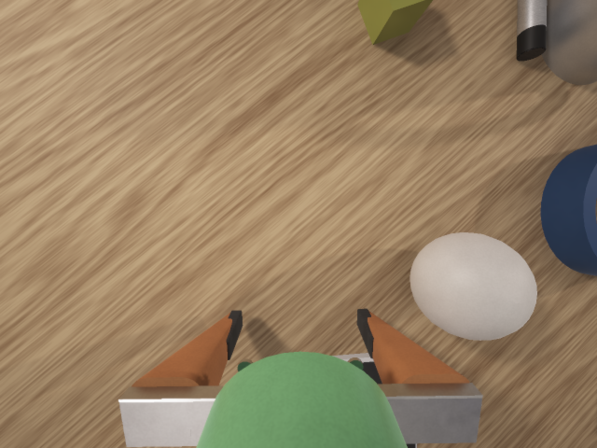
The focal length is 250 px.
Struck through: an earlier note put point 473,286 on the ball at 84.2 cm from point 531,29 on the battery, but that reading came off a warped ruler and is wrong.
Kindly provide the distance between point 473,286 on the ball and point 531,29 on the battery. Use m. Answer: ~0.172m
